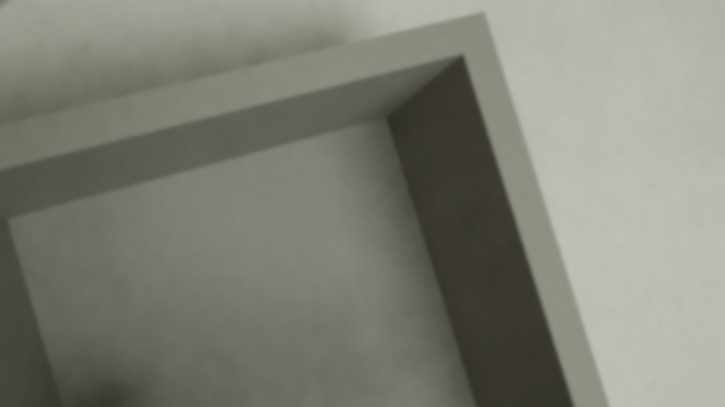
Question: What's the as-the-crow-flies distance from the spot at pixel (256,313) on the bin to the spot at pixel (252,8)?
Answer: Roughly 0.084 metres.

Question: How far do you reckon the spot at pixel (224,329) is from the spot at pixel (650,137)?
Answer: They're about 0.144 metres apart.

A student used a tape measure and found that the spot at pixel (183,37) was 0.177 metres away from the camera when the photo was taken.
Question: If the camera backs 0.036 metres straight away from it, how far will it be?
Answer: That would be 0.213 metres.

